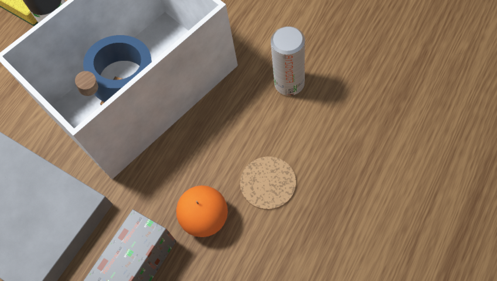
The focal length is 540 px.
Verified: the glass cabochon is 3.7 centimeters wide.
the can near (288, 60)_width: 5 centimeters
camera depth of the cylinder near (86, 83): 82 centimeters
